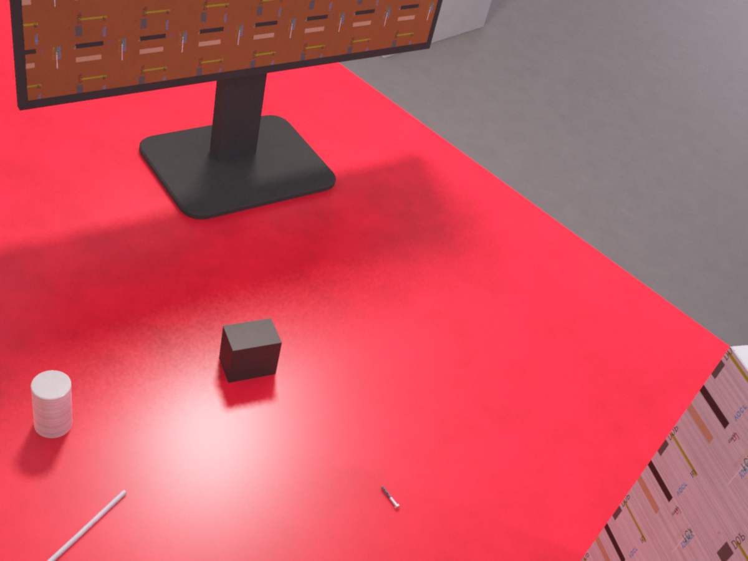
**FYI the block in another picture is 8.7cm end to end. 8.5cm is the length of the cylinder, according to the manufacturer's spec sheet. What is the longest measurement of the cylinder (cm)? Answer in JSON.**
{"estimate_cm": 8.5}

